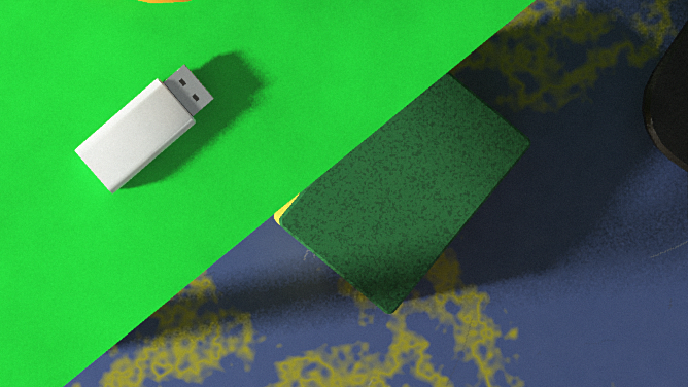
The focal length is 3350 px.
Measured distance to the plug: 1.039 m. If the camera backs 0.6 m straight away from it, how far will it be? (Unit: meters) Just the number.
1.639
